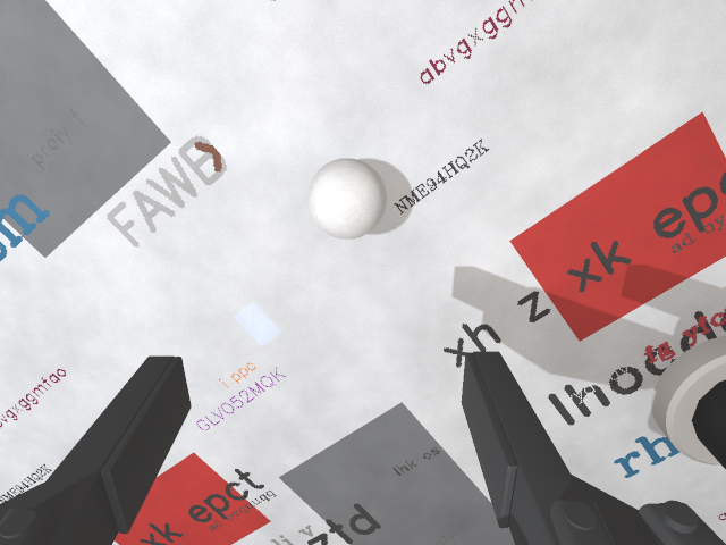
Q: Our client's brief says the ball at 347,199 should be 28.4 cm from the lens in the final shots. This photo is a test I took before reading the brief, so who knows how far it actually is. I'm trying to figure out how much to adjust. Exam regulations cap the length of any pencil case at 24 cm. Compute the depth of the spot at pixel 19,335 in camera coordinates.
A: 31.4 cm.
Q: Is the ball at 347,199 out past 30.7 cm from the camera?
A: No.
